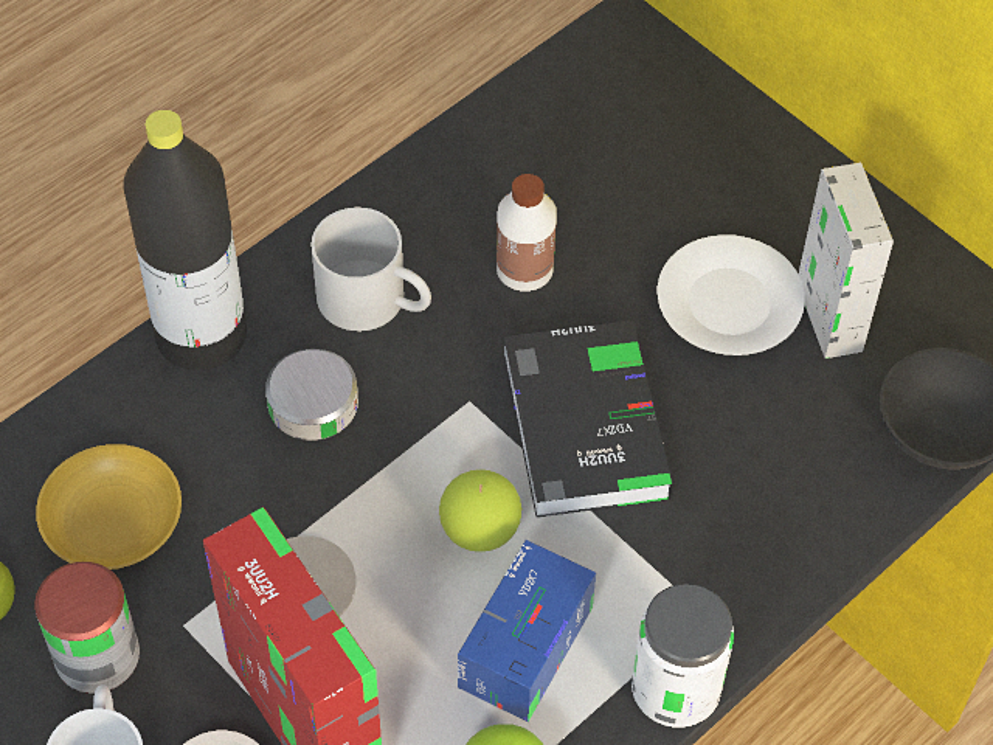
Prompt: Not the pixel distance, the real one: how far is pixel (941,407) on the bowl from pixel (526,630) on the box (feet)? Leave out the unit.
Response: 1.6

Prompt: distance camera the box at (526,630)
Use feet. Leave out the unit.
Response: 6

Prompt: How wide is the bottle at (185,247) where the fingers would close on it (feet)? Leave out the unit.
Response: 0.3

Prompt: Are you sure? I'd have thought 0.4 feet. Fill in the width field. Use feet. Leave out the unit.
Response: 0.3

